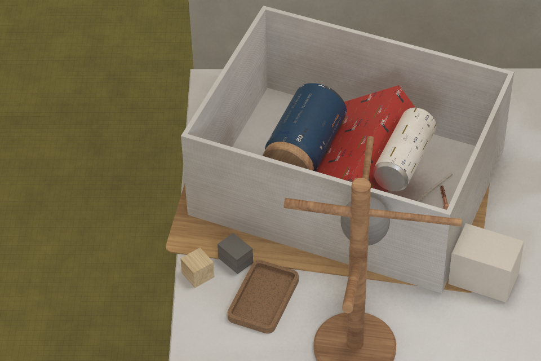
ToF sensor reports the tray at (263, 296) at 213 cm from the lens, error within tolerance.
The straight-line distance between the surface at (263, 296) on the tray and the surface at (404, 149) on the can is 28 cm.
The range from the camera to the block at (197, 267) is 213 cm.
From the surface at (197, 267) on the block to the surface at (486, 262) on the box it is 40 cm.
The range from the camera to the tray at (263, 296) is 213 cm.
